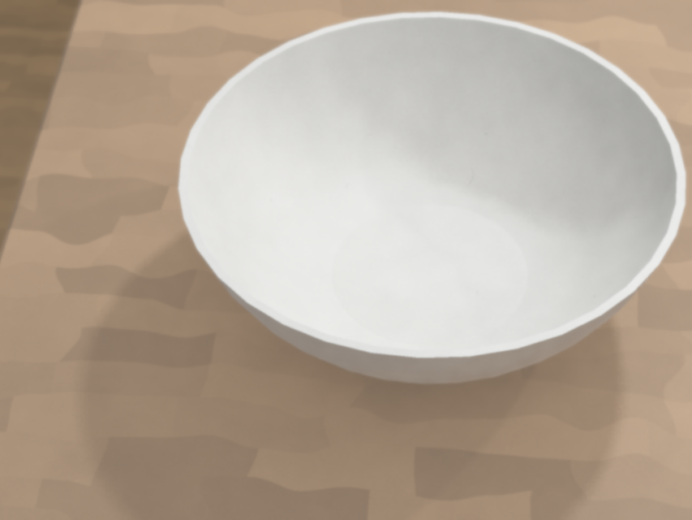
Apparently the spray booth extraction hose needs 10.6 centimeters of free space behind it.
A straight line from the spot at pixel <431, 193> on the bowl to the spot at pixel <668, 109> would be 11.5 centimeters long.
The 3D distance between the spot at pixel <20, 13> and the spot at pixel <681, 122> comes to 164.4 centimeters.
